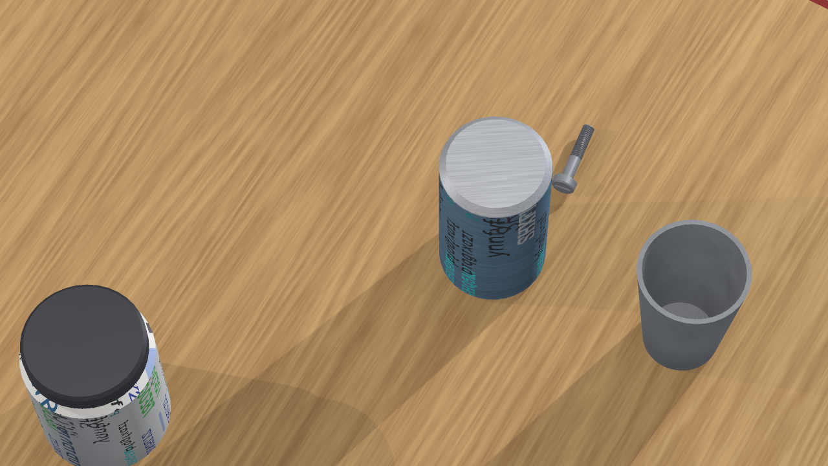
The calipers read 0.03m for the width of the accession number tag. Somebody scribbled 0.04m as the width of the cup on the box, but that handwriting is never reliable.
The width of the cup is 0.06m.
